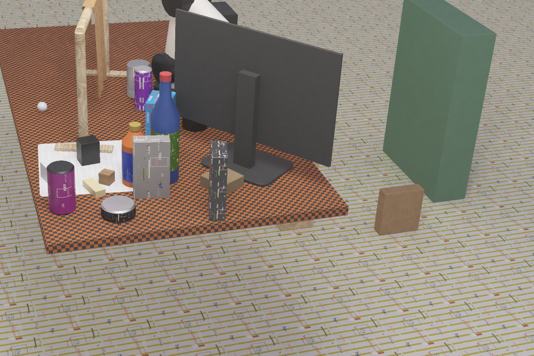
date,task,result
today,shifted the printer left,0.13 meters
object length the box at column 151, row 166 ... 0.17 meters
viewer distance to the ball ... 2.74 meters
